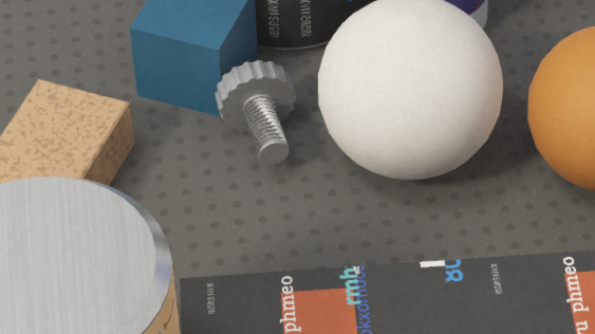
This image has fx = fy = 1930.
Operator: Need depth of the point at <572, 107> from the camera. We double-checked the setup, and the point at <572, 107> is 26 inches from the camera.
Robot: 26 inches
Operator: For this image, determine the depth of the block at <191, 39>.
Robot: Approx. 27.7 inches
